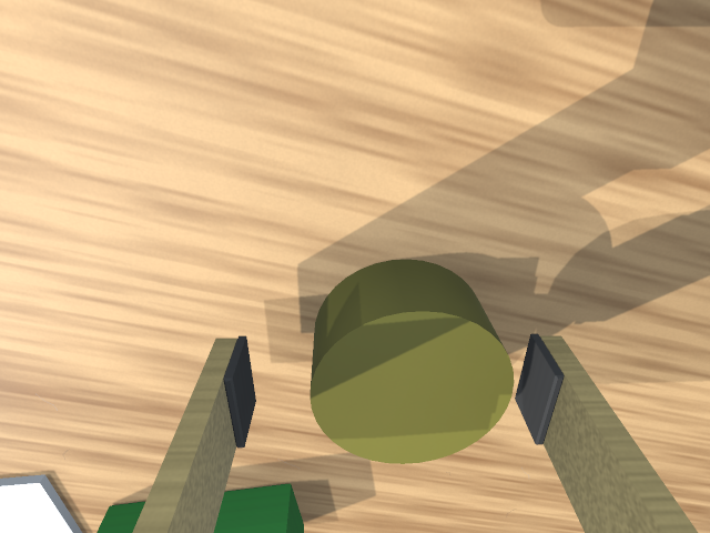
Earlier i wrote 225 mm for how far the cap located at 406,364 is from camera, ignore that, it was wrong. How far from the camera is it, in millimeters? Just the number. 103
